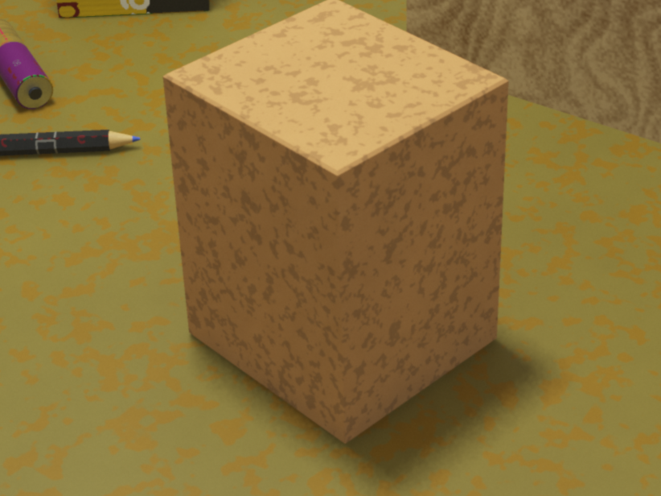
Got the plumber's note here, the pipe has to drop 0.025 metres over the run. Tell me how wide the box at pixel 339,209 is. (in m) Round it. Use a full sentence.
In reality, the box at pixel 339,209 is 0.09 metres wide.

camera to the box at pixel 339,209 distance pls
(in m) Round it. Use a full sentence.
Along the camera's viewing axis, the box at pixel 339,209 is 0.38 metres out.

